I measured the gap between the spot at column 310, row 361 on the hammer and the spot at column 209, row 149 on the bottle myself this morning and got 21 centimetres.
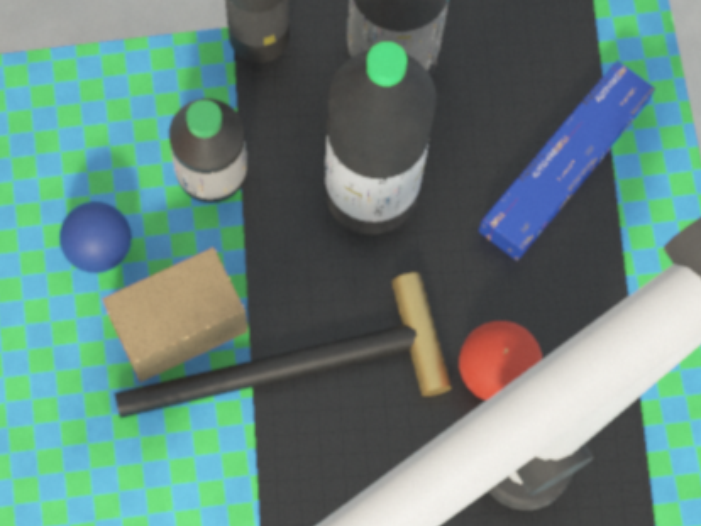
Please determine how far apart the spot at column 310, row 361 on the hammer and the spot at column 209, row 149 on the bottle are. 21 centimetres.
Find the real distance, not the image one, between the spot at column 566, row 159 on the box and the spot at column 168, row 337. 40 centimetres.
